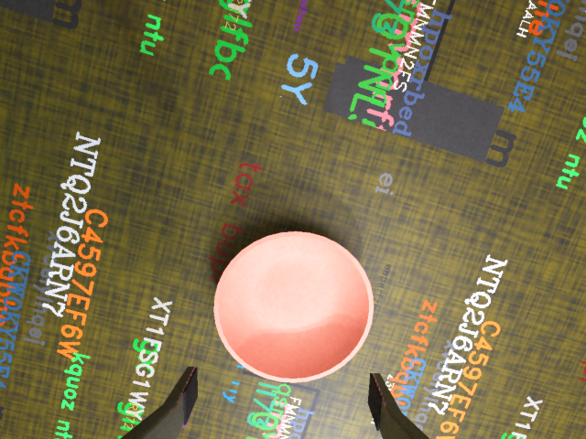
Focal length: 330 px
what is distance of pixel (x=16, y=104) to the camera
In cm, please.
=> 21.2 centimetres.
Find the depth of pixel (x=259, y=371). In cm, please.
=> 22.1 centimetres.
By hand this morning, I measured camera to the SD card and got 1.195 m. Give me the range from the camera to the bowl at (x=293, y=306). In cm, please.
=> 23.5 centimetres.
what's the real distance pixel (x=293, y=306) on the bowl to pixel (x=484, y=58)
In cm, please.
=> 21.3 centimetres.
